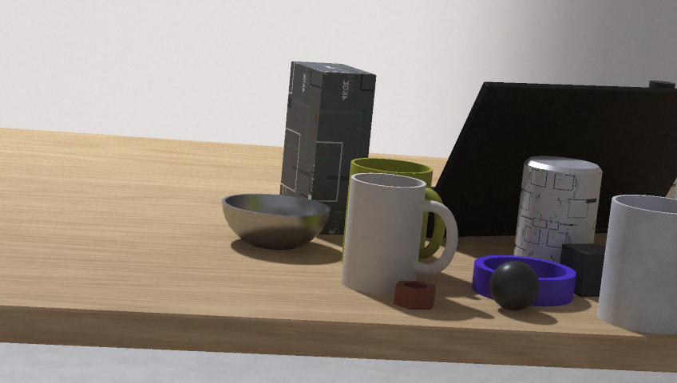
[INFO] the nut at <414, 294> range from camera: 1.3 m.
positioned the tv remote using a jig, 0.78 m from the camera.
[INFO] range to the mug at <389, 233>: 1.3 m.
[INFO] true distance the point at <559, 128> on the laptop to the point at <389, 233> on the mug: 0.3 m.
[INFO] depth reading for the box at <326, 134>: 1.5 m.
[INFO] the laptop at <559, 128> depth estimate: 1.5 m.
